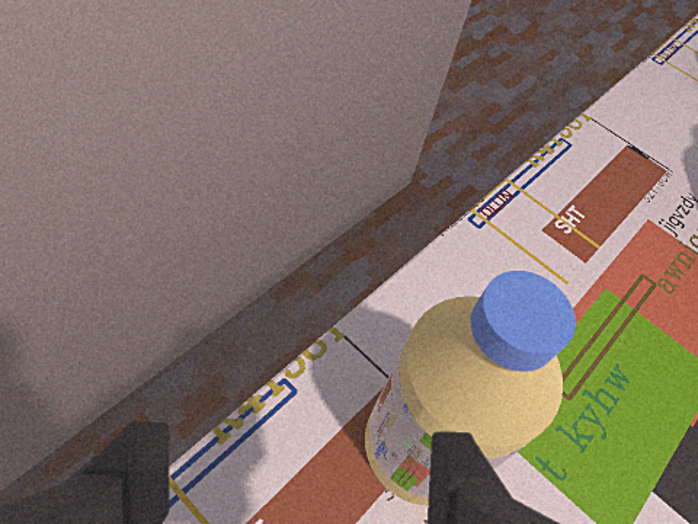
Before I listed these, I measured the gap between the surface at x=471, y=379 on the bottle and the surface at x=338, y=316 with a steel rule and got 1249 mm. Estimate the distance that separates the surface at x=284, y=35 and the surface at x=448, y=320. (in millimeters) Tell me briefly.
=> It comes to 753 mm.
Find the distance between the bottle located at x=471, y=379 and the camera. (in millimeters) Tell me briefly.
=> That's 244 mm.
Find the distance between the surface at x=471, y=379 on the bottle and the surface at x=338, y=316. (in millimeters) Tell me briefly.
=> I'll go with the given 1249 mm.
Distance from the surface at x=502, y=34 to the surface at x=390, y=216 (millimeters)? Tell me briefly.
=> Straight line: 1126 mm.
